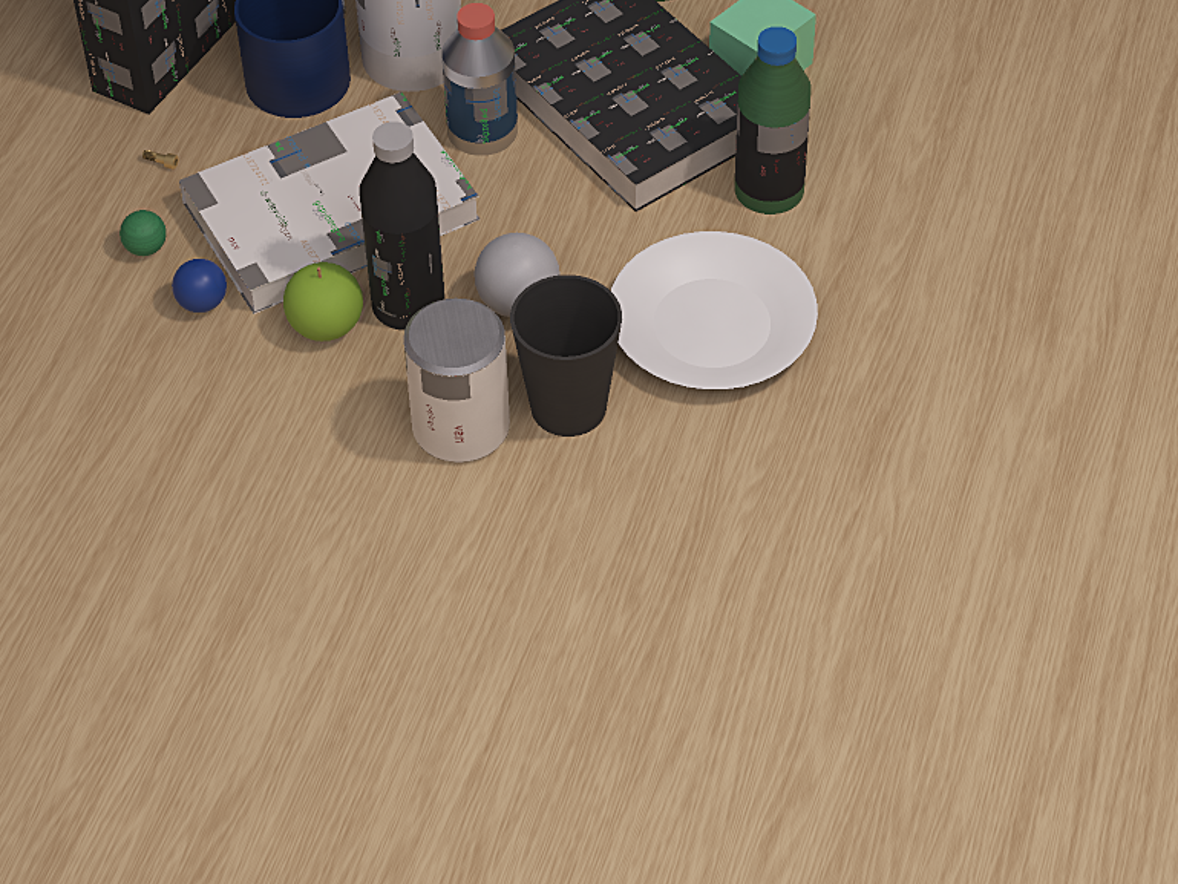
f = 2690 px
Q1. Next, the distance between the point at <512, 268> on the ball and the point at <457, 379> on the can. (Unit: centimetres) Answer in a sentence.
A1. That's roughly 15 cm.

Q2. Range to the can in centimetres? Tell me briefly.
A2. 194 cm or so.

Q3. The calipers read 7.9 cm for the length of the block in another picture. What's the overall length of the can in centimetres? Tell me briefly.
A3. Somewhere around 12 cm.

